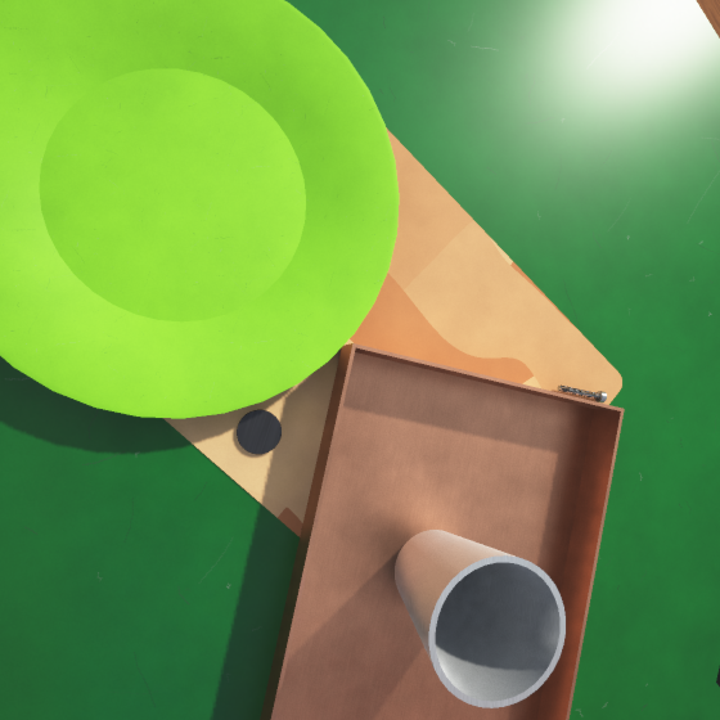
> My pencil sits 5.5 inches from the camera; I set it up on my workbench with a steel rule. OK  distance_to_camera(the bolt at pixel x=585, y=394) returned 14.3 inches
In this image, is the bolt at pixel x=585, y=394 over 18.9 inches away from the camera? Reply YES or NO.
NO
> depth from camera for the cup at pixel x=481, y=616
12.3 inches
